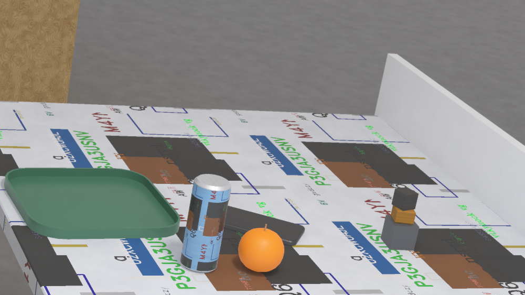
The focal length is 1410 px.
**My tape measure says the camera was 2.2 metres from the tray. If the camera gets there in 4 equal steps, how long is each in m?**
Going by the figure you gave, it's 0.55 metres.

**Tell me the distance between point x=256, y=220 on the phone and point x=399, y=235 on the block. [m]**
I get 0.23 metres.

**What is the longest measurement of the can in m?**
It's 0.14 metres long.

